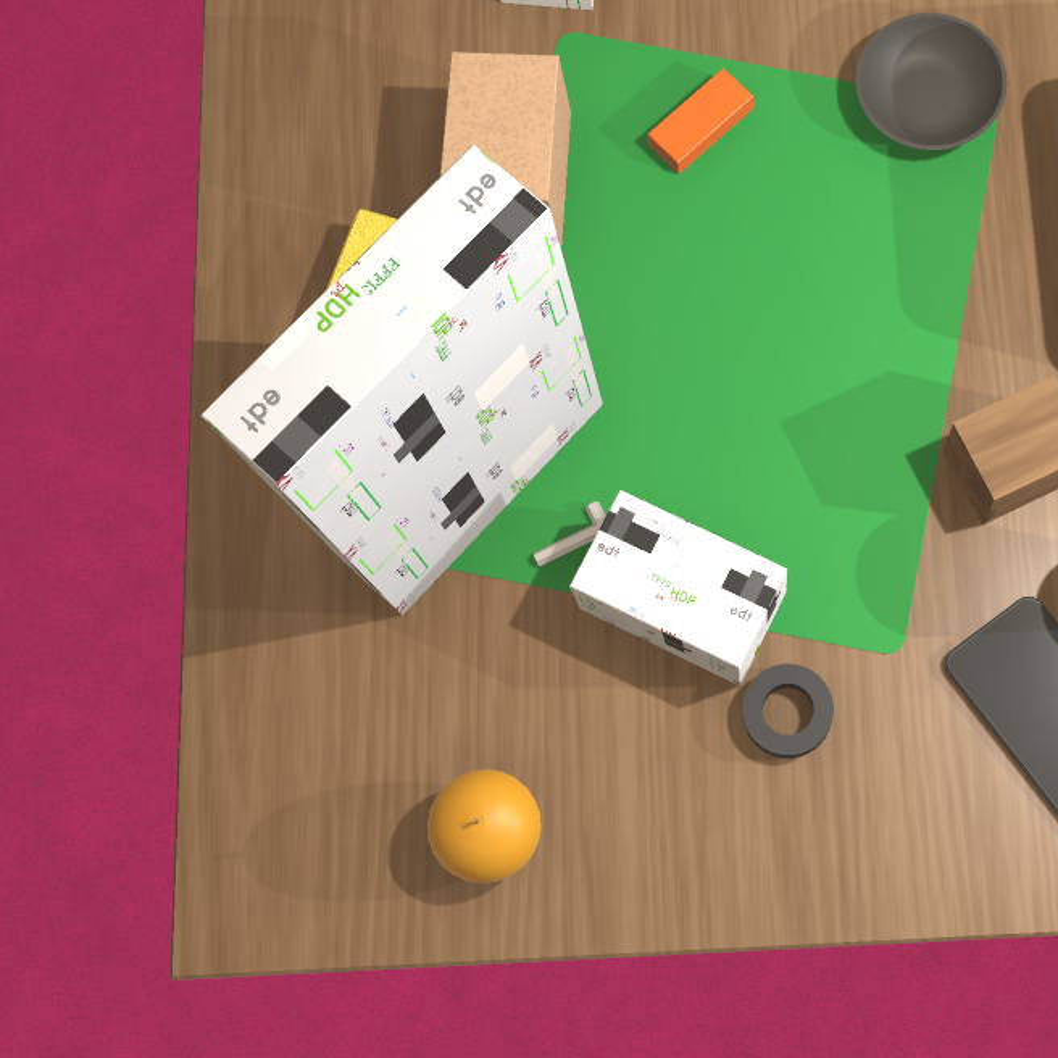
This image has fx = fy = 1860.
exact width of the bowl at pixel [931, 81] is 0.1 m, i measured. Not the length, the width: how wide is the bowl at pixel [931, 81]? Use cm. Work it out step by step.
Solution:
Physical span ≈ 10.0 cm (from the question)
No estimate is needed, so the answer is 10.0 cm.
